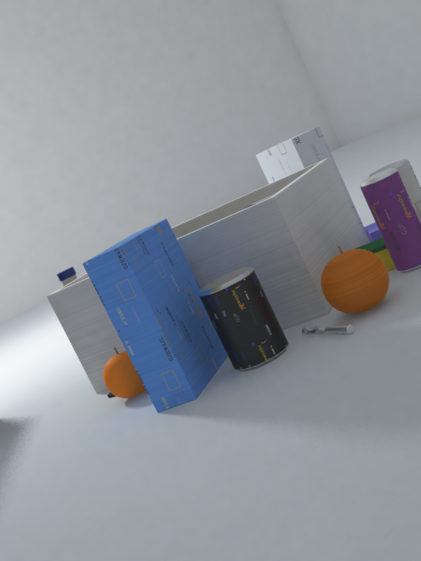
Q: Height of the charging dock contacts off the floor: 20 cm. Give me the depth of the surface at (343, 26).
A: 420.5 cm.
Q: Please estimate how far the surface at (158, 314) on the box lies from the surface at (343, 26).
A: 365.6 cm.
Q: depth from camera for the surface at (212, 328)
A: 104.5 cm.
